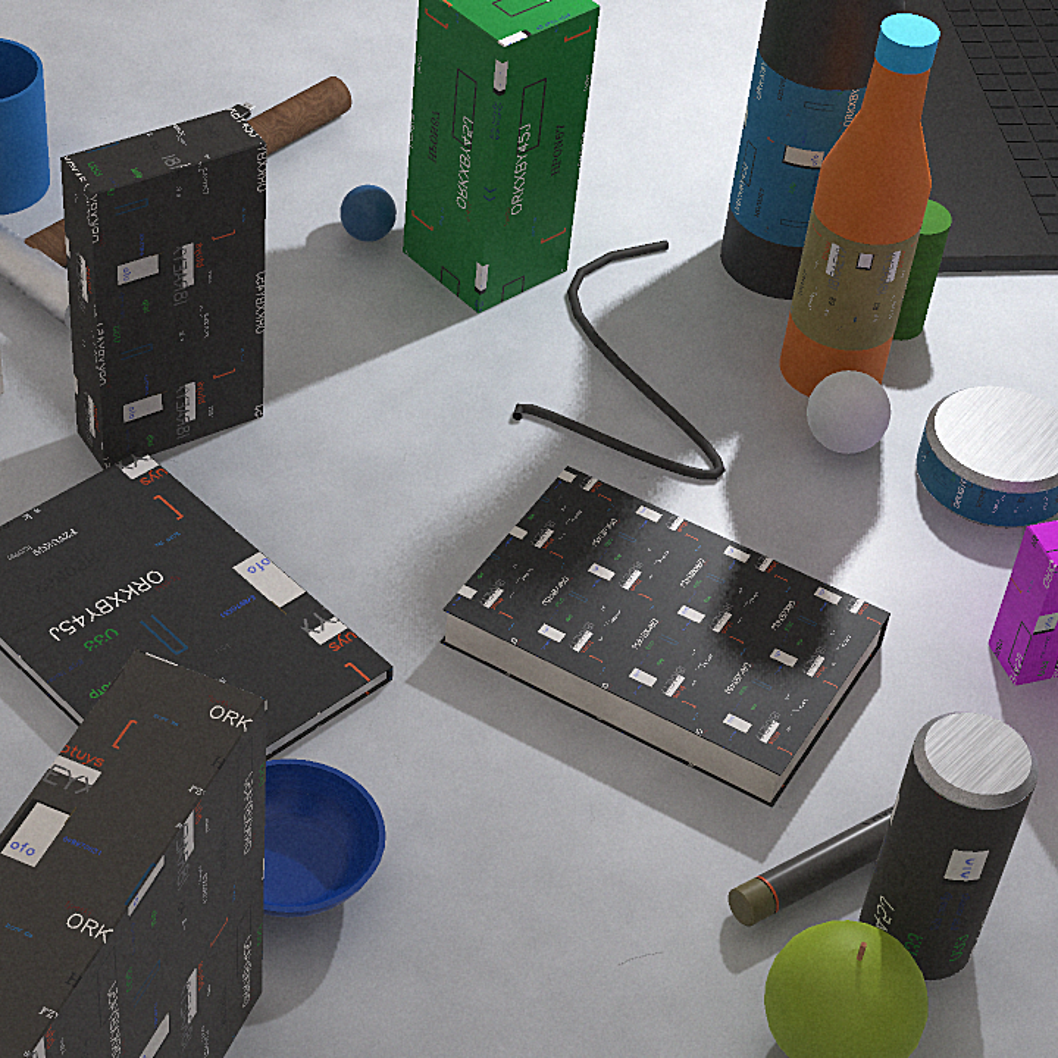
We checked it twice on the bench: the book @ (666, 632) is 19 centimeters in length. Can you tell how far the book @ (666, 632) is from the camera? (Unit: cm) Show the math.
Real span = 19.0 cm (from the question)
Opposite edges: (498, 545), (836, 712)
Apparent span = √((836 - 498)² + (712 - 545)²) = 377 px
Focal length ≈ 2400 px
Depth = focal length · real span / apparent span = 2400 · 19.0 / 377 = 121.0 cm
